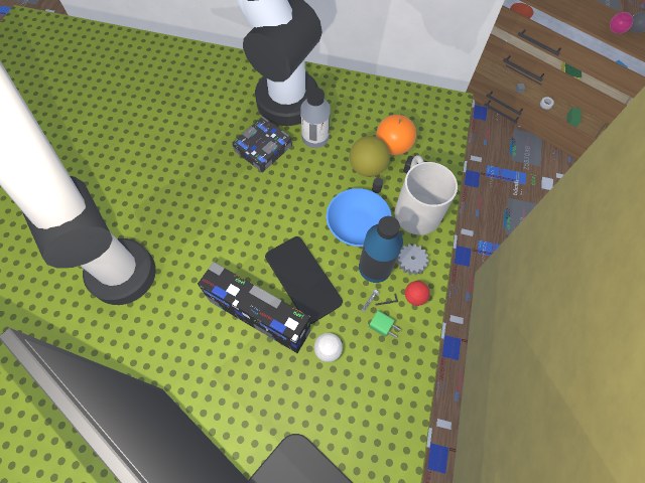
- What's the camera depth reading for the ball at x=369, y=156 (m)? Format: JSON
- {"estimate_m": 0.778}
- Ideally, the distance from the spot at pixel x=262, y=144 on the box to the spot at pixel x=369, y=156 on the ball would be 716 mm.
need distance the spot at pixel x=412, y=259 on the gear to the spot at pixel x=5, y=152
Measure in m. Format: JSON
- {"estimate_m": 0.579}
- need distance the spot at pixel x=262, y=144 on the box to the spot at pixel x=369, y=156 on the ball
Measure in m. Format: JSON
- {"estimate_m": 0.201}
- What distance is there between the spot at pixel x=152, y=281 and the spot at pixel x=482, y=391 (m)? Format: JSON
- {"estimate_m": 1.023}
